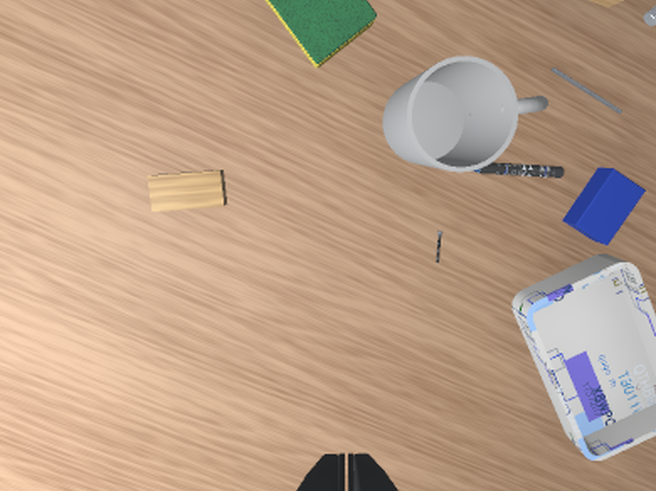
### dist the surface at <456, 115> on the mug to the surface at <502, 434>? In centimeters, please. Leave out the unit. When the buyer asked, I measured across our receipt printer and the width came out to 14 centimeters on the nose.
29.2

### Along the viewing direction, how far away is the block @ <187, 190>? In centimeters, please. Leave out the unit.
41.2

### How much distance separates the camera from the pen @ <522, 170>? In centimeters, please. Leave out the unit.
42.2

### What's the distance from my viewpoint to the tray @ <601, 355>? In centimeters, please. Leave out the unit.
46.3

